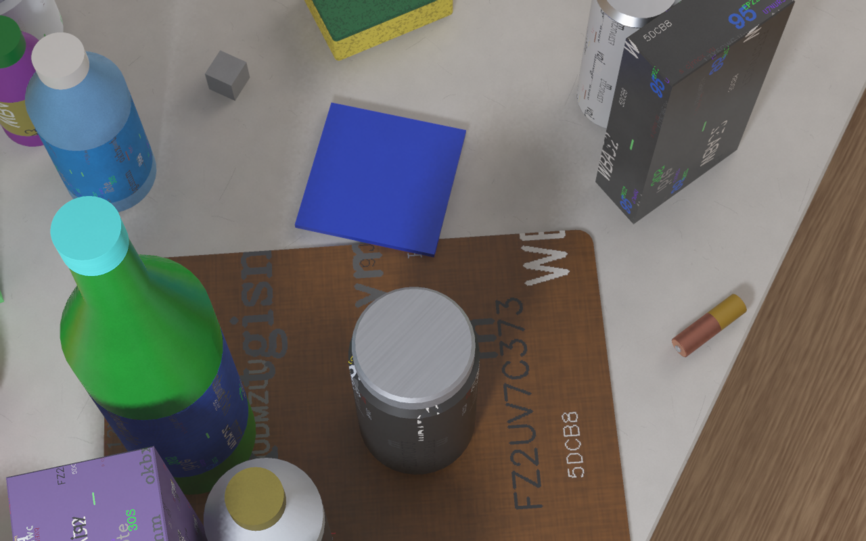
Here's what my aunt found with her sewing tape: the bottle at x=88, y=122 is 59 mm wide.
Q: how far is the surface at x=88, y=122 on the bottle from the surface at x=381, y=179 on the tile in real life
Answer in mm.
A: Approximately 195 mm.
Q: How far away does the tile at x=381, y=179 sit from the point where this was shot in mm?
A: Approximately 968 mm.
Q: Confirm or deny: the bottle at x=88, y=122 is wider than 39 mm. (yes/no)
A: Yes.
